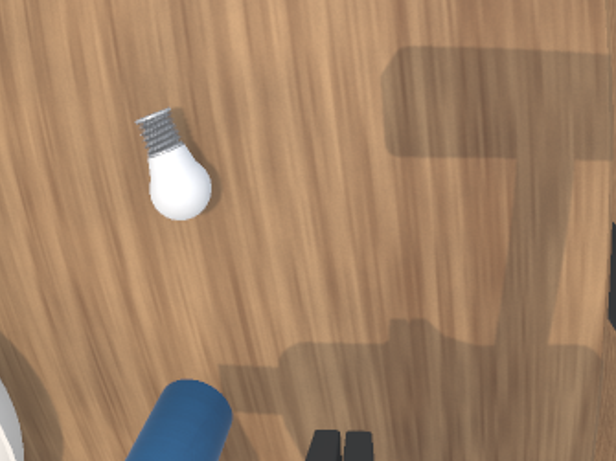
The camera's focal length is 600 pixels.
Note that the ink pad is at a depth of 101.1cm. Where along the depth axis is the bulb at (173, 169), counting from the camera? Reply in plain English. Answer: The depth is 17.4cm.
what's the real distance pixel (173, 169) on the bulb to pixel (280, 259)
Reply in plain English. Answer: 4.7cm
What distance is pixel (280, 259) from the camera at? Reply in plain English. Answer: I'd estimate 19.7cm.
